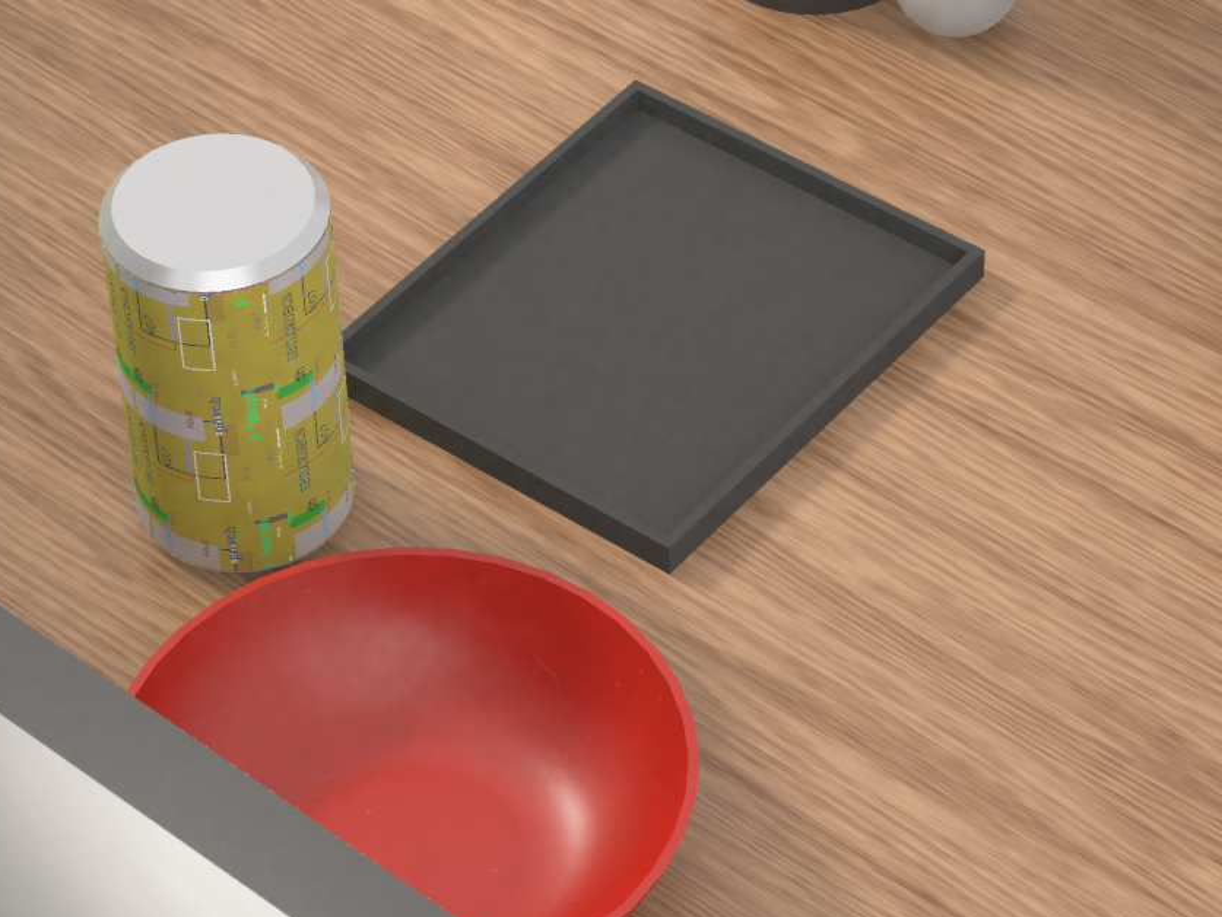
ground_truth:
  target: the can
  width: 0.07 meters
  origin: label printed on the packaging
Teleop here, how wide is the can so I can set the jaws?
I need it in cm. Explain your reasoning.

True size = 7.0 cm (given)
No estimate is needed, so the answer is 7.0 cm.
